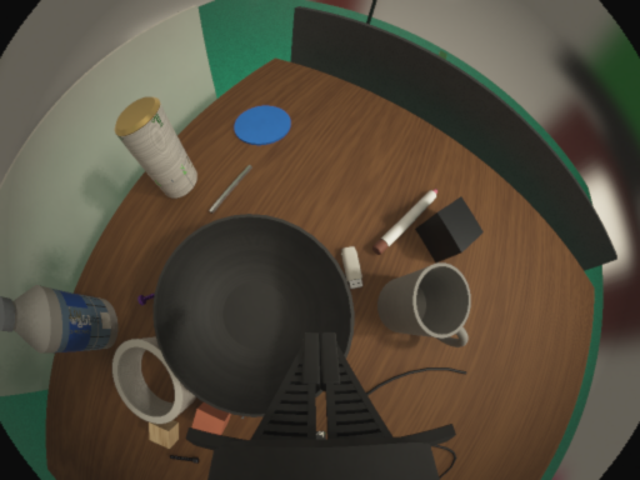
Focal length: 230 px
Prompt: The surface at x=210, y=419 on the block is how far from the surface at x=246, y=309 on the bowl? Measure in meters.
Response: 0.125 meters

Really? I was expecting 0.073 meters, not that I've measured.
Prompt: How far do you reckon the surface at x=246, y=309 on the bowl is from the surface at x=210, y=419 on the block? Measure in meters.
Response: 0.125 meters

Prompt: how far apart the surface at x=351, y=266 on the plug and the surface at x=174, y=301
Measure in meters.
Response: 0.191 meters

